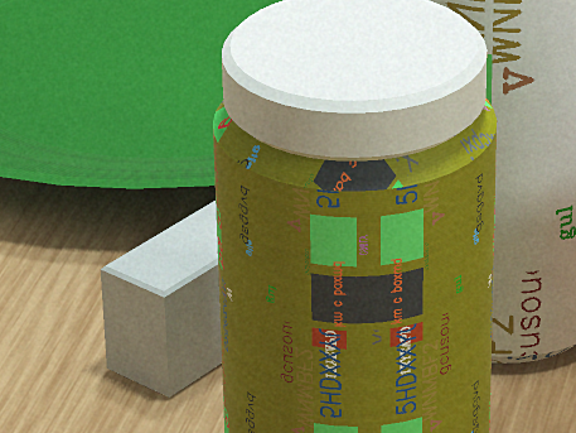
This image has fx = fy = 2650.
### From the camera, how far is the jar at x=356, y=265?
0.59 m

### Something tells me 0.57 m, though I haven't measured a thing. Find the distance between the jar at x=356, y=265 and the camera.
0.59 m

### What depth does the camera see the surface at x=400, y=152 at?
0.58 m

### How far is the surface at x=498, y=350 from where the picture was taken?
0.71 m

